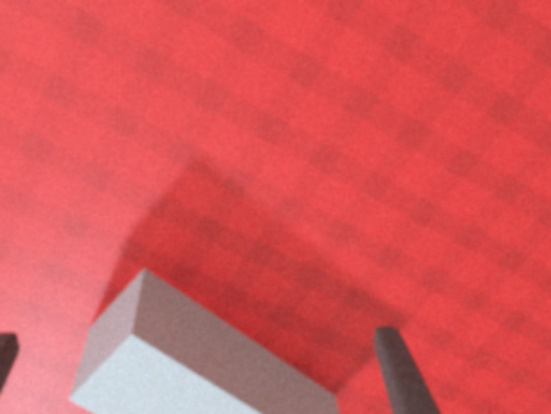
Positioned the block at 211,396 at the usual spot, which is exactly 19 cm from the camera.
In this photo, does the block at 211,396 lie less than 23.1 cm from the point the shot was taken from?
yep

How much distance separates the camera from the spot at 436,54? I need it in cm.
18.6 cm

